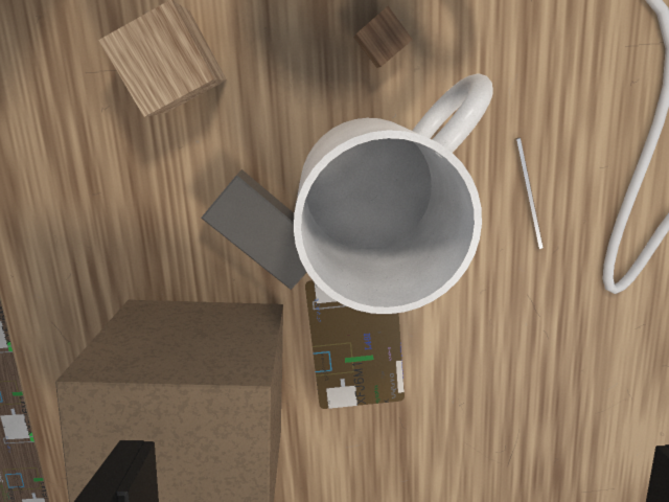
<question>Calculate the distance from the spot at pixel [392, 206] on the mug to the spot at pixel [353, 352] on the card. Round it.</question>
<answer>about 0.09 metres</answer>
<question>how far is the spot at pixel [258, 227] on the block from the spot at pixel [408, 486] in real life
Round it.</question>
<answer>about 0.21 metres</answer>
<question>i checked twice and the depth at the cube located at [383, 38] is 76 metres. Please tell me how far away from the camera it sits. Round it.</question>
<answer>Roughly 0.27 metres. The 76 metres figure must have the wrong number or unit.</answer>
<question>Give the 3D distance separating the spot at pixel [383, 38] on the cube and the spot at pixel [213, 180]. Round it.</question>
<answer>about 0.12 metres</answer>
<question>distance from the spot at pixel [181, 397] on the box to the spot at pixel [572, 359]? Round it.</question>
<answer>about 0.24 metres</answer>
